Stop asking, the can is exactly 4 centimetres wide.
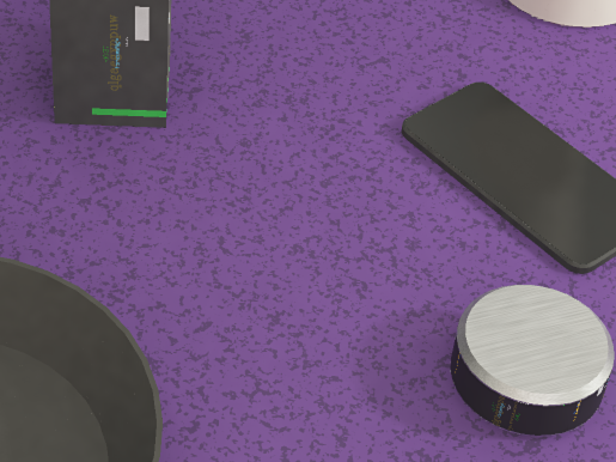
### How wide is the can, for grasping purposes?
4 centimetres

